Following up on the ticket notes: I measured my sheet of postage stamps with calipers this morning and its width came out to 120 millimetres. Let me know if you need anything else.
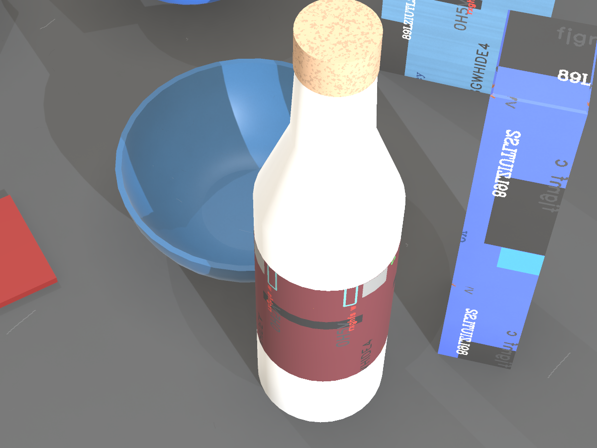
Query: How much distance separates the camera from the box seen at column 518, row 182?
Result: 504 millimetres.
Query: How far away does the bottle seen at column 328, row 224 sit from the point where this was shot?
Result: 481 millimetres.
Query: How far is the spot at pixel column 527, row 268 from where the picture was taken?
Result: 549 millimetres.
